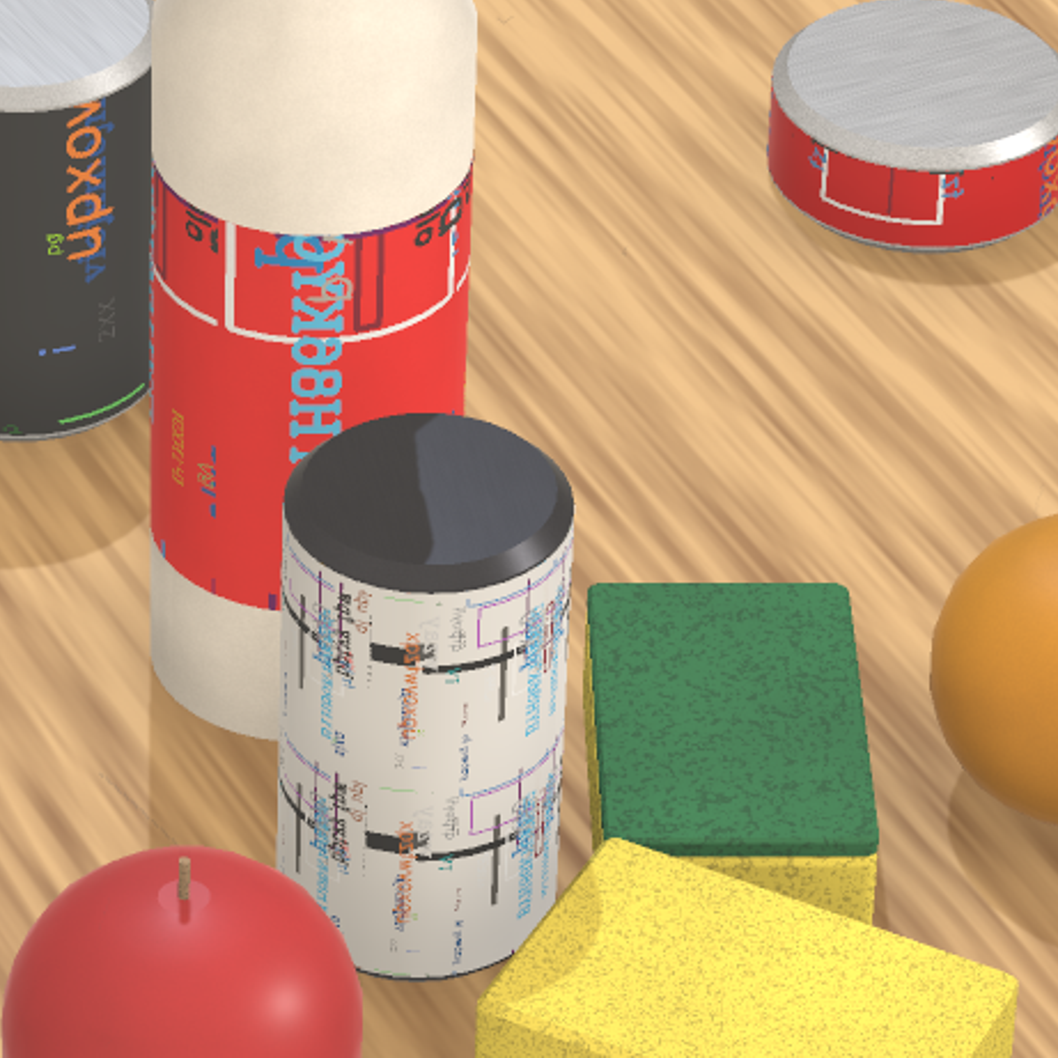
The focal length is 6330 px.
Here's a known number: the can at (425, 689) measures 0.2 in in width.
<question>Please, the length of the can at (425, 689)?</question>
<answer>approximately 0.4 ft</answer>
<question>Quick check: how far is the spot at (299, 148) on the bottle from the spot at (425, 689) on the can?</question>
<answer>approximately 0.4 ft</answer>
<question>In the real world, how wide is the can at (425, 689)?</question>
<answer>0.2 in can't be right. It looks like about 0.2 ft.</answer>
